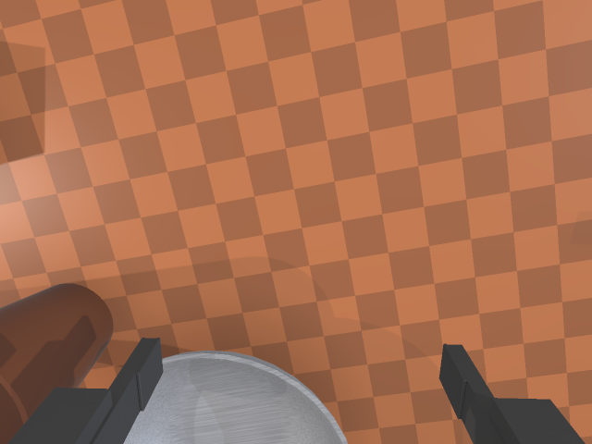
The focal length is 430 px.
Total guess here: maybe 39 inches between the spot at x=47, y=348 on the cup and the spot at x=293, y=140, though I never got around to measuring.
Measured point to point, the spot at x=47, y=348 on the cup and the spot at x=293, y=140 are 6.7 inches apart.
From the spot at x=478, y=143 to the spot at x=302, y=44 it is 4.4 inches.
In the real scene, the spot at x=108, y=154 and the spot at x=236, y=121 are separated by 3.2 inches, point to point.
